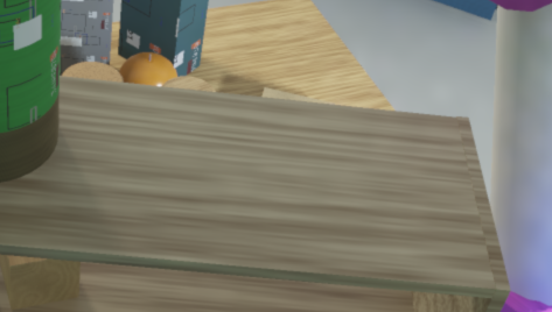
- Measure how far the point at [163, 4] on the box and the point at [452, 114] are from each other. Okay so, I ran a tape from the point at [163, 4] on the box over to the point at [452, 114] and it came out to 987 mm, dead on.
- 987 mm
